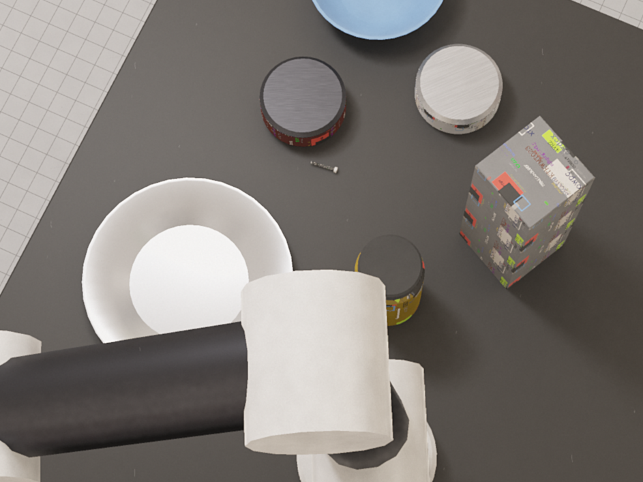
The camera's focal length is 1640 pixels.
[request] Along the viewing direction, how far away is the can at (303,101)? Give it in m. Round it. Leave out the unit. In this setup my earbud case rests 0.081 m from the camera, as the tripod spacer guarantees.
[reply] 1.6
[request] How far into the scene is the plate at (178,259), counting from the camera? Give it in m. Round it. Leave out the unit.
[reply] 1.6
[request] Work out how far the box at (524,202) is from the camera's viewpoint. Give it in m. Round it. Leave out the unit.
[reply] 1.4
